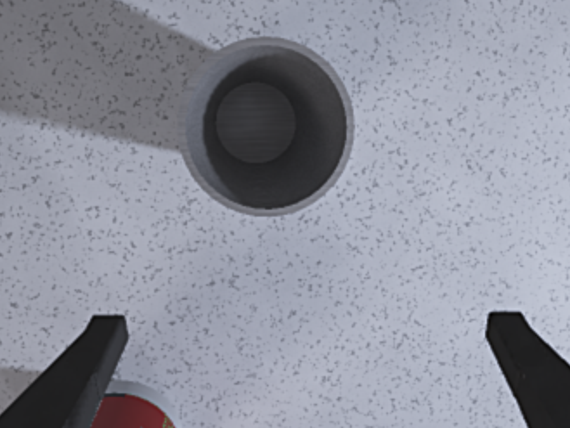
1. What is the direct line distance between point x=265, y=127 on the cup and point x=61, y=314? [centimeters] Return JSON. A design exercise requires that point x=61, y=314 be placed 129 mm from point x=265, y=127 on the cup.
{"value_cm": 14.6}
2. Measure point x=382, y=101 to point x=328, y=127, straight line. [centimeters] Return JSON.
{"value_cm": 7.5}
